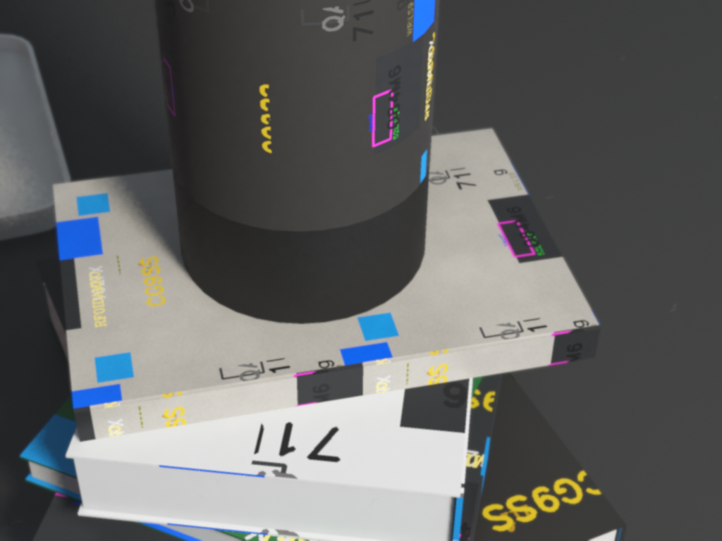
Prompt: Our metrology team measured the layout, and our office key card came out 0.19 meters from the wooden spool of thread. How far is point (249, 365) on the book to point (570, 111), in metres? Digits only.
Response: 0.358

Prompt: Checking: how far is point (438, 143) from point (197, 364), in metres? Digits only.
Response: 0.15

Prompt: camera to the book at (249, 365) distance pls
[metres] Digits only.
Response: 0.418

